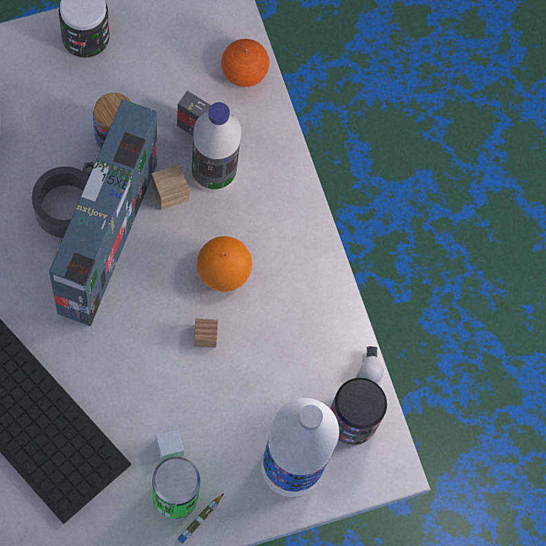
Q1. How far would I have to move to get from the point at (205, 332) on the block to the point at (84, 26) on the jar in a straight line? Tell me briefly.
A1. About 0.51 m.

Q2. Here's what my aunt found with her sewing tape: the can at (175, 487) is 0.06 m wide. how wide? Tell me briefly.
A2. You said it's 0.06 m.

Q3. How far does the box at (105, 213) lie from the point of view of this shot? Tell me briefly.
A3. It's 2.09 m away.

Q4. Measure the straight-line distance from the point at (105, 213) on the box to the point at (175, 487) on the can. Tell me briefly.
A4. Straight line: 0.37 m.

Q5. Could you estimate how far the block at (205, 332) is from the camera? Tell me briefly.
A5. The depth is 2.2 m.

